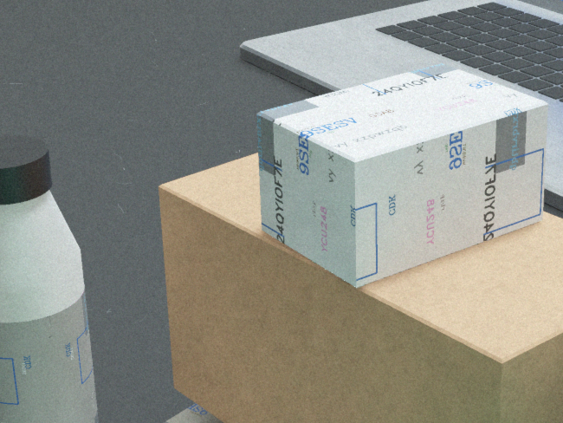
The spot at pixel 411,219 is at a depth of 40.5 cm.
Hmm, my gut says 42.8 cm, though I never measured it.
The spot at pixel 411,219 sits 40.5 cm from the camera.
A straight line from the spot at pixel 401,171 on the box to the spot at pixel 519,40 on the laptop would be 57.2 cm long.
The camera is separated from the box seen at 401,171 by 39.6 cm.
